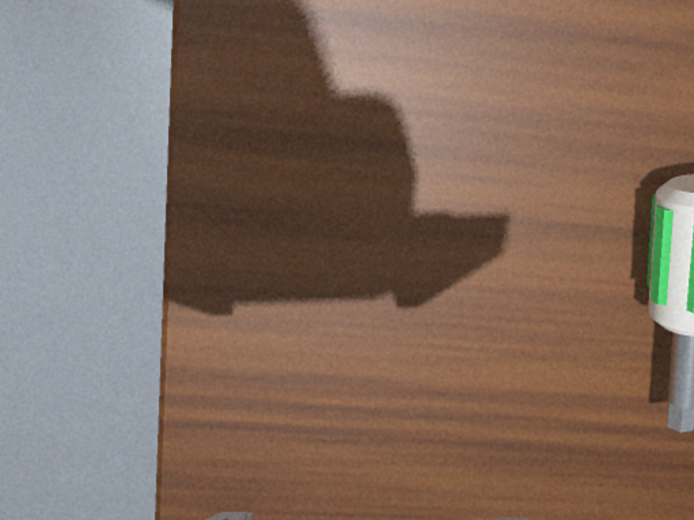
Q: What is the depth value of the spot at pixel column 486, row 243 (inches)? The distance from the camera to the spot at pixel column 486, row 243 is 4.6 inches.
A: 4.6 inches.
